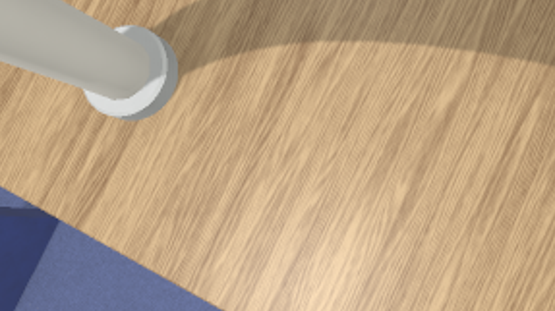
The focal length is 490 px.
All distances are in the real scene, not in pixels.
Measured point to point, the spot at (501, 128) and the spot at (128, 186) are 13.9in apart.
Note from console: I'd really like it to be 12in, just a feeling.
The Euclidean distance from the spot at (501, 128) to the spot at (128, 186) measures 13.9in.
